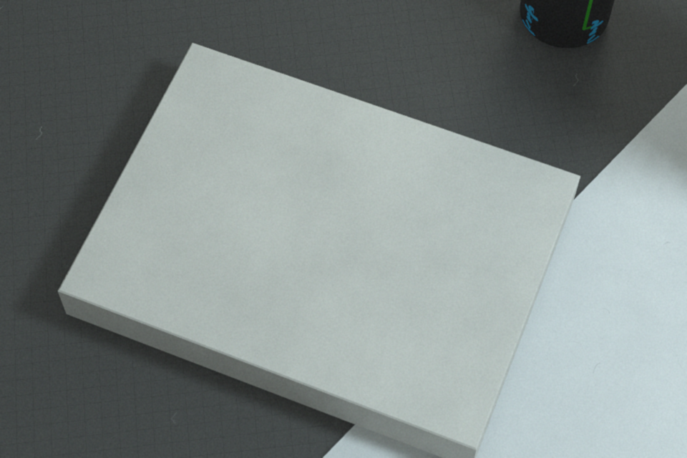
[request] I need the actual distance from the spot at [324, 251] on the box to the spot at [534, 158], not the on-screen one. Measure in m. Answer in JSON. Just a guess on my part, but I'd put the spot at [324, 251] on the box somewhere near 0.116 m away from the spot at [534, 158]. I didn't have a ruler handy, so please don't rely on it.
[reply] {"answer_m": 0.143}
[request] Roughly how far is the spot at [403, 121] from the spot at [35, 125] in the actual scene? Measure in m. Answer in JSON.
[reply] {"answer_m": 0.211}
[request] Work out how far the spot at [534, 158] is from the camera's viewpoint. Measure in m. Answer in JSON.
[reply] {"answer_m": 0.855}
